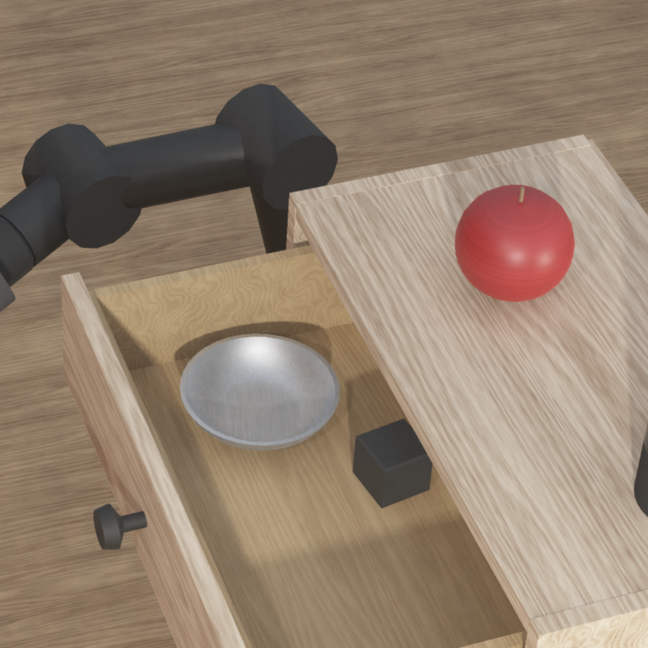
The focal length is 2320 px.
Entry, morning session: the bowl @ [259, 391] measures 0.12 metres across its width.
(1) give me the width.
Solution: 0.12 metres
